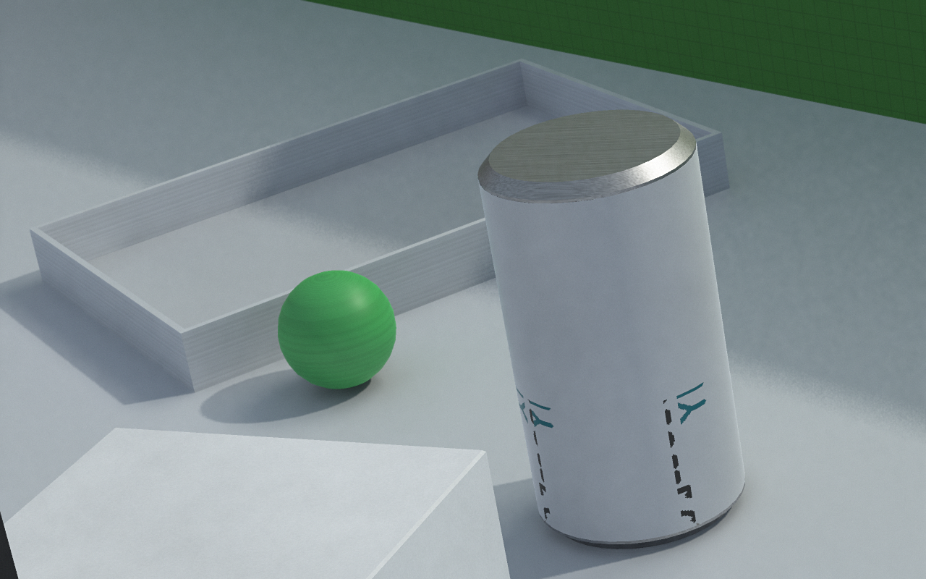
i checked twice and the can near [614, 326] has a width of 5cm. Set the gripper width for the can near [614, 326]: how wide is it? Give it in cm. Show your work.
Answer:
Real size = 5.0 cm (from the question)
No estimate is needed, so the answer is 5.0 cm.
